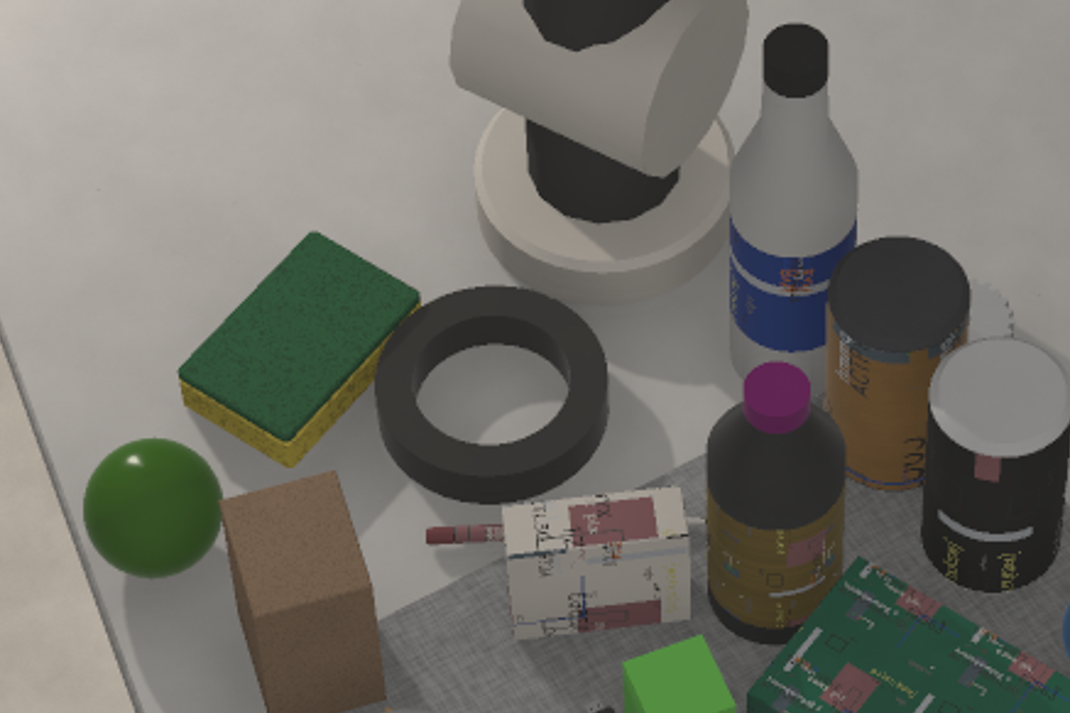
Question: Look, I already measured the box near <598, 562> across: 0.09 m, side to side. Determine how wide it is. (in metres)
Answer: 0.09 m.

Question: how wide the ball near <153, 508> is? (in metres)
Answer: 0.07 m.

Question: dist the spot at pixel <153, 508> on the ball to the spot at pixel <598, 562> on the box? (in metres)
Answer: 0.23 m.

